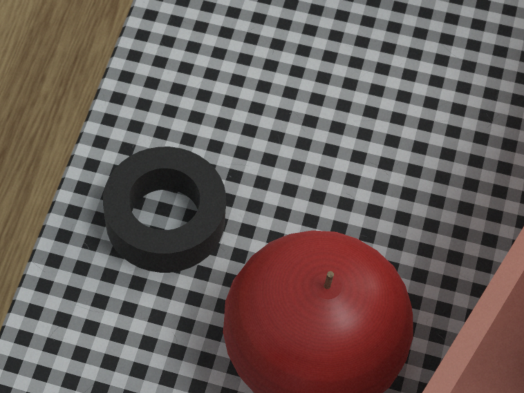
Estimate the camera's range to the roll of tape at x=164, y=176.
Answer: 50.3cm
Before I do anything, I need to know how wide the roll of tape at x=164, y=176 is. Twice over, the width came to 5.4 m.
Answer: Roughly 5.4cm. The 5.4 m figure must have the wrong number or unit.
